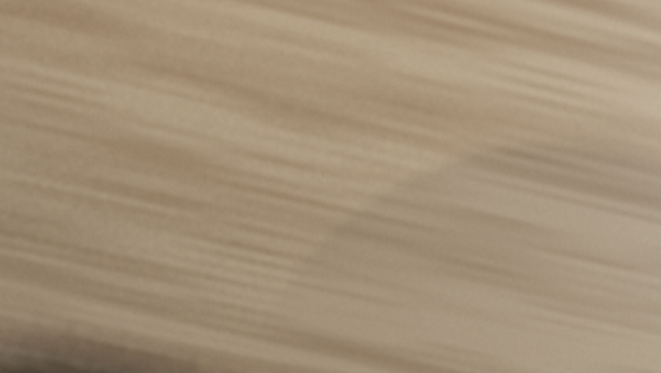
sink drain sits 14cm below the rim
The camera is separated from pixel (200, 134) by 18.6cm.
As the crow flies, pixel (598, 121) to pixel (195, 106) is 6.4cm.
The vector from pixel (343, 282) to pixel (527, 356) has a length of 3.5cm.
